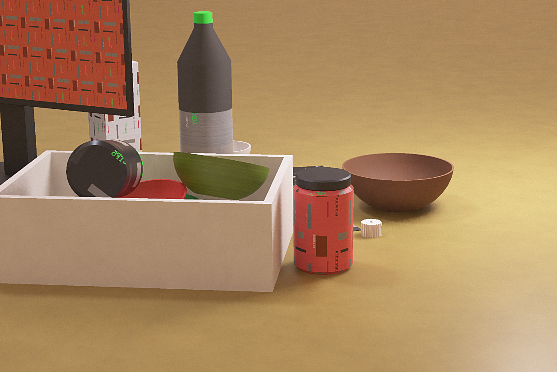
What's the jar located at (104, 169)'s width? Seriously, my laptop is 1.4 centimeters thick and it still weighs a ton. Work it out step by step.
Distance from the camera ≈ 153.4 cm
Edge pixels: (104, 140), (104, 197)
Size in pixels = 197 − 140 = 57 px
Focal length ≈ 1140 px
Physical size = distance from the camera × size in pixels ÷ focal length = 153.4 × 57 ÷ 1140 = 7.7 cm
